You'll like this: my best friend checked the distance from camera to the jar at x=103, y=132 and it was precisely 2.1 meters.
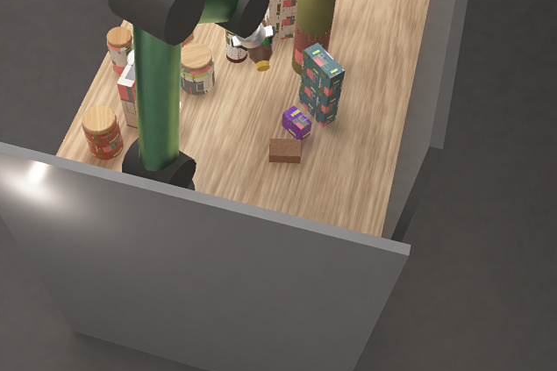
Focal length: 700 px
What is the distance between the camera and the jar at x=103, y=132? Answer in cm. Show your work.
Distance from the camera = 210.0 cm, as given
Answer: 210.0 cm
